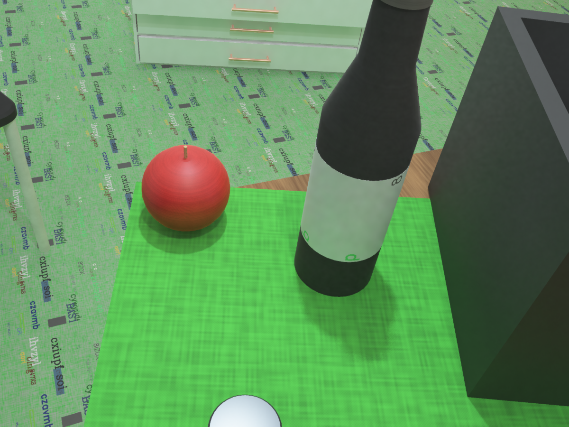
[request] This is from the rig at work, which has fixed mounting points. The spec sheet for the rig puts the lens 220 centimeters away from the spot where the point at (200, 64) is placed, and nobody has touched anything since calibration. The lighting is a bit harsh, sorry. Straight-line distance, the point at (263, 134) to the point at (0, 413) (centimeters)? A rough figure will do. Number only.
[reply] 114
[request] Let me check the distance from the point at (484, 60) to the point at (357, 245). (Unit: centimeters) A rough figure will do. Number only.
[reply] 16
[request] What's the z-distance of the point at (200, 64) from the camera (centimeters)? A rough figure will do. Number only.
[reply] 220
